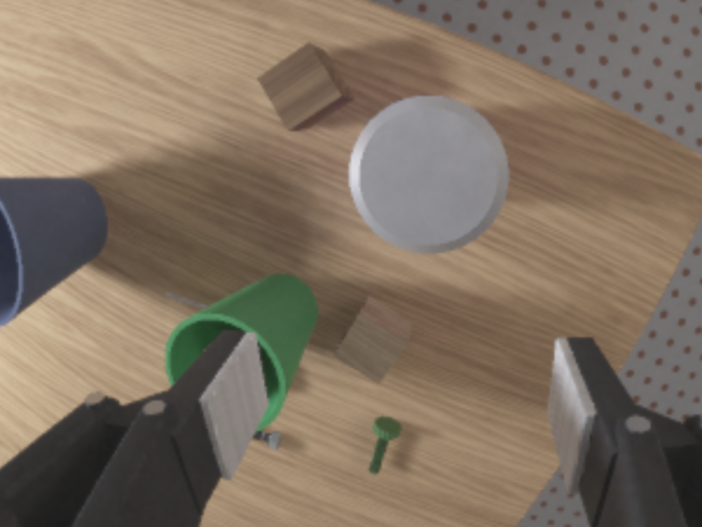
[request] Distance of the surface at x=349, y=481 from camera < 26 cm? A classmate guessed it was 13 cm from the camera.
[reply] no
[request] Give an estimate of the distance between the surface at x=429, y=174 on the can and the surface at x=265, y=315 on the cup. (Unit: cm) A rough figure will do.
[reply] 13 cm
